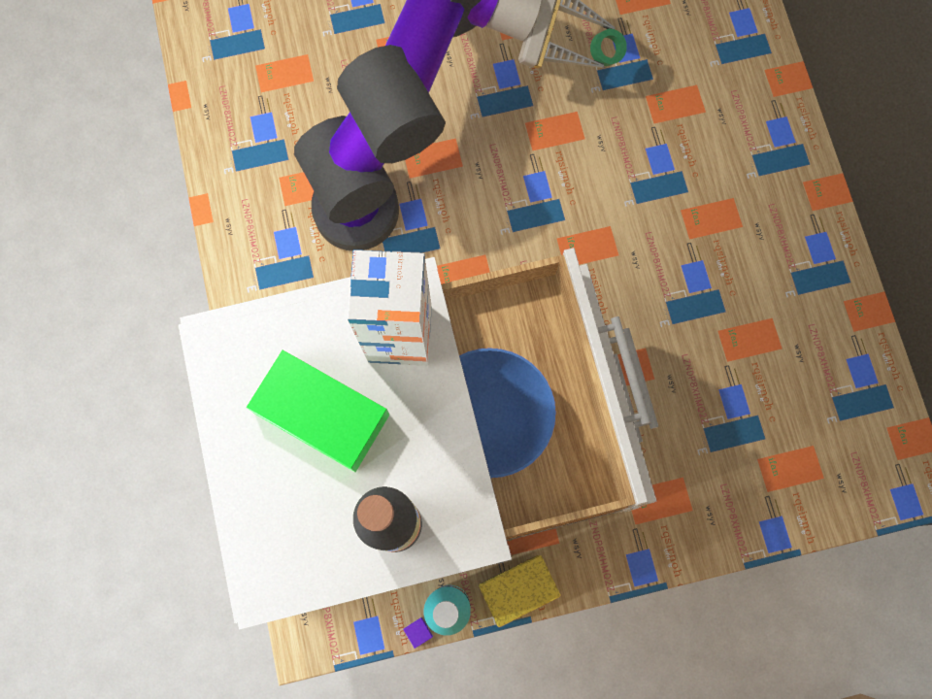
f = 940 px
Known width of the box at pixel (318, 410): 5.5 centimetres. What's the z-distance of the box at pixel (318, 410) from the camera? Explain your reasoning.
Real span ≈ 5.5 cm (as stated)
Opposite edges: (301, 440), (335, 380)
Apparent span = √((335 - 301)² + (440 - 380)²) = 69 px
Distance from the camera = focal length · real span / apparent span = 940 · 5.5 / 69 = 74.9 cm
